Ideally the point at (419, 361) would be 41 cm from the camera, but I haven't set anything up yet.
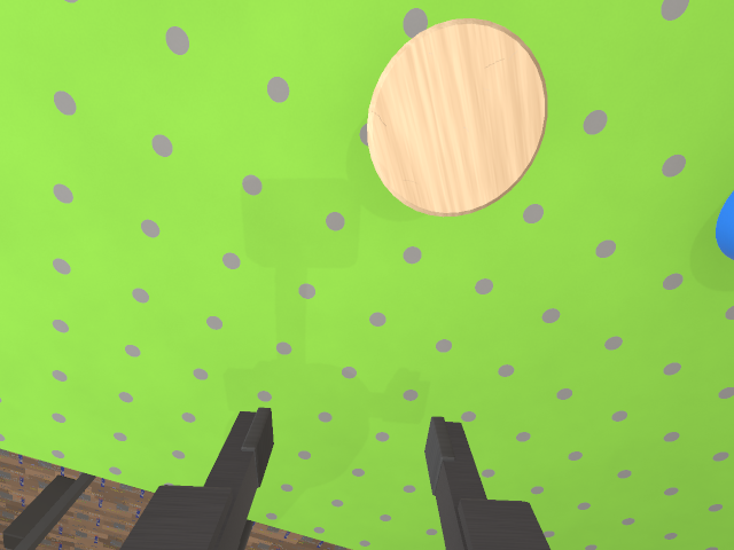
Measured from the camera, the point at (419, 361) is 18 cm away.
